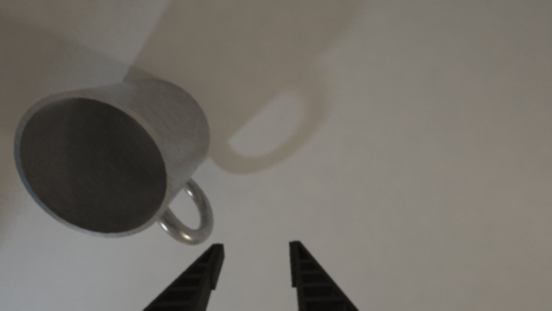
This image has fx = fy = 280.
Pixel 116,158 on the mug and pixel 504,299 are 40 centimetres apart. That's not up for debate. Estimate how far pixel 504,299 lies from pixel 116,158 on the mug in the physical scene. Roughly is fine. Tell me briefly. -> 40 centimetres
